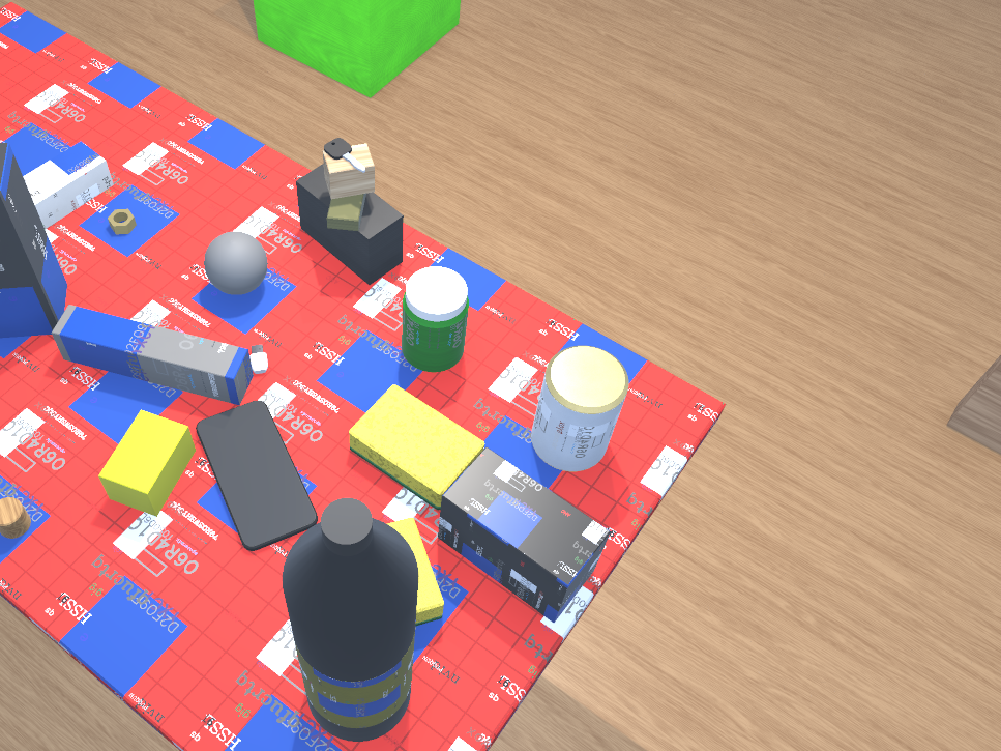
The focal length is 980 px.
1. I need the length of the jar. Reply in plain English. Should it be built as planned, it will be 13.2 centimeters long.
Along its longest axis, the jar measures 10.6 centimeters.
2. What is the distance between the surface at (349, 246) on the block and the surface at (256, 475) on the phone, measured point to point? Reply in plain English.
From the surface at (349, 246) on the block to the surface at (256, 475) on the phone it is 27.9 centimeters.
